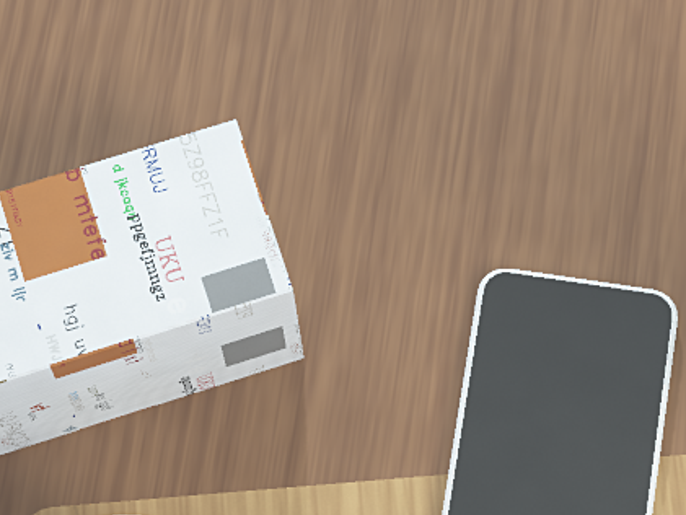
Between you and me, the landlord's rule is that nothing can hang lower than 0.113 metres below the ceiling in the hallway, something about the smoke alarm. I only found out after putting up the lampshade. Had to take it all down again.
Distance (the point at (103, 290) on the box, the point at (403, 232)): 0.132 metres
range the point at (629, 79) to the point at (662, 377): 0.118 metres
